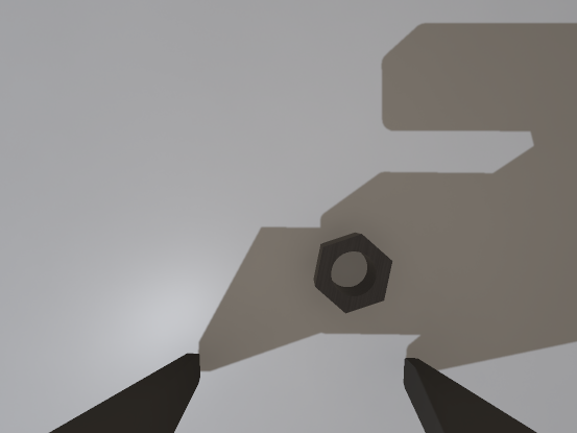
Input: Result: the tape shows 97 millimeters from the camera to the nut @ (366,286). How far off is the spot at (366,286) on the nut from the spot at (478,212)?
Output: 54 millimeters
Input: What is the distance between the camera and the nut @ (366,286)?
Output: It's 97 millimeters, as stated.
